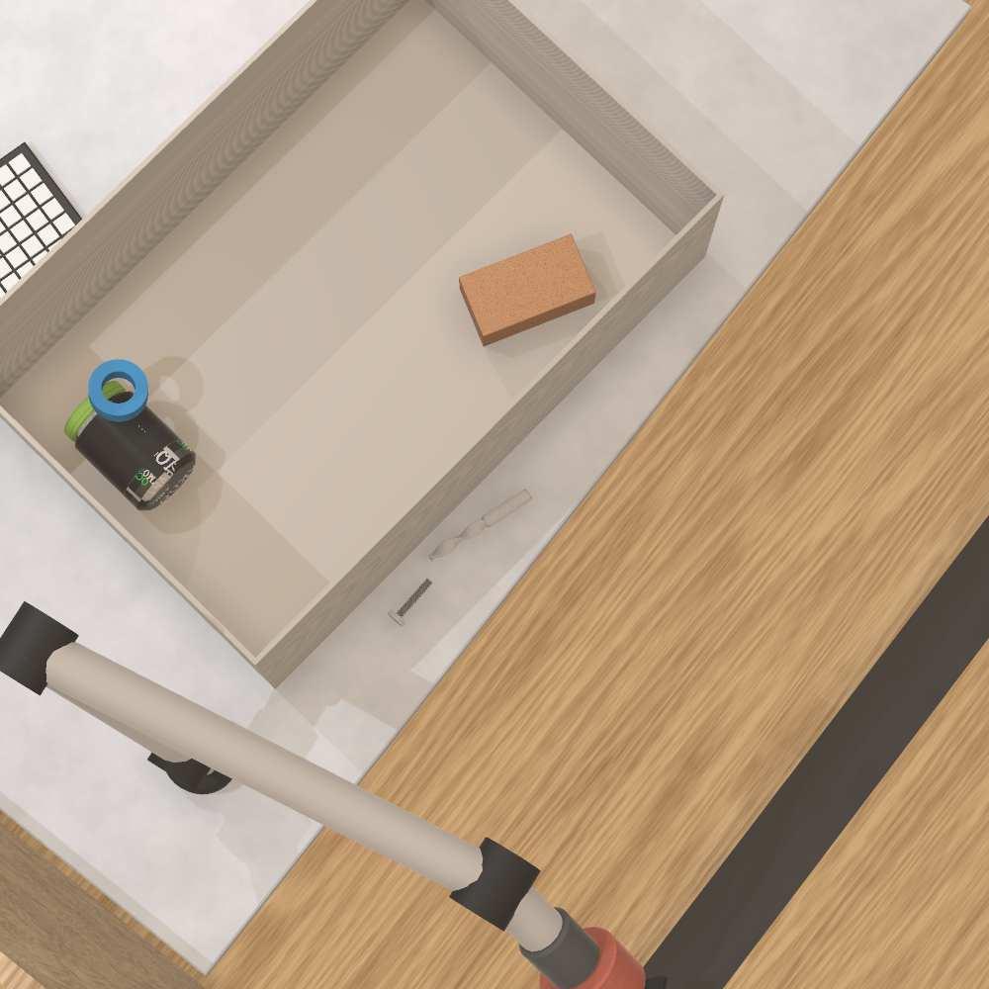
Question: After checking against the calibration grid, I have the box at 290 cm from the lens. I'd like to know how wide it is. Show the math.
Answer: Distance = 290.0 cm (given)
Edges: (514, 256), (540, 323)
Size in the image = √((540 − 514)² + (323 − 256)²) = 72 px
Focal length ≈ 2650 px
Actual size = distance × size in the image / focal length = 290.0 × 72 / 2650 = 7.9 cm
